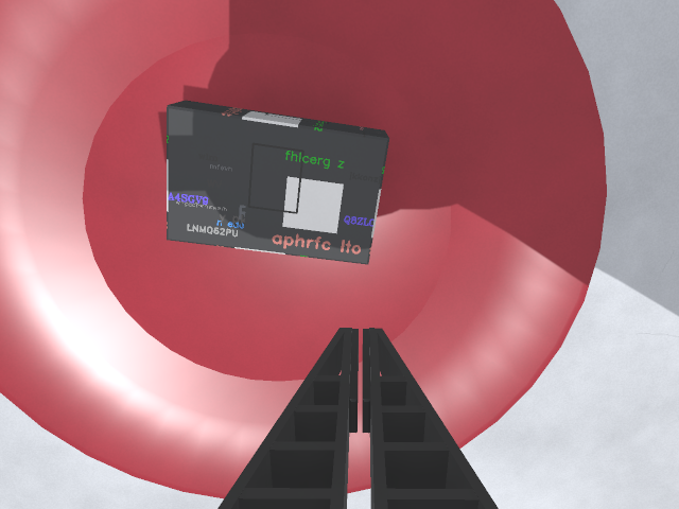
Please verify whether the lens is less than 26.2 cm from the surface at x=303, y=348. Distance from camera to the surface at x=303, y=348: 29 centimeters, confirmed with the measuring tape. No.
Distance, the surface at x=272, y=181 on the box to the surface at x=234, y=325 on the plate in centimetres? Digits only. 9.9
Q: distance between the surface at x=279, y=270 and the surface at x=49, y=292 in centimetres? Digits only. 12
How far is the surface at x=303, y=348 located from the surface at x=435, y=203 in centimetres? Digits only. 11.4
